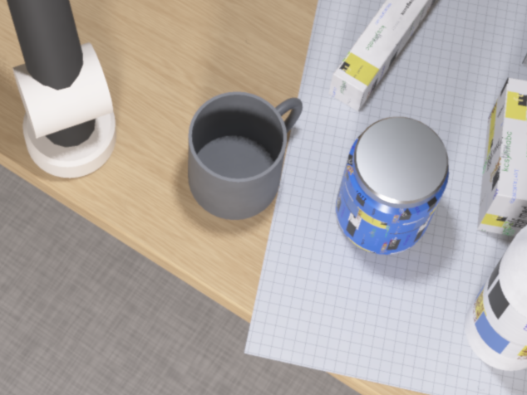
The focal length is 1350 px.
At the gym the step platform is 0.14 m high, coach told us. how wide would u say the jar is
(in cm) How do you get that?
Depth ≈ 116.7 cm
Opposite edges: (346, 164), (437, 205)
Size in the image = √((437 − 346)² + (205 − 164)²) = 100 px
True size = depth × size in the image ÷ focal length = 116.7 × 100 ÷ 1350 = 8.6 cm
